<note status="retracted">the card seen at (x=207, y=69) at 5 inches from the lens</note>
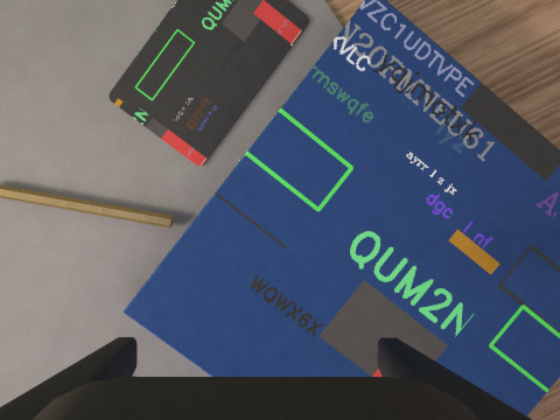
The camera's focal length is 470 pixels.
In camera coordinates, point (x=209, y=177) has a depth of 9 inches.
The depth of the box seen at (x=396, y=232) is 8 inches.
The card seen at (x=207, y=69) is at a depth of 9 inches.
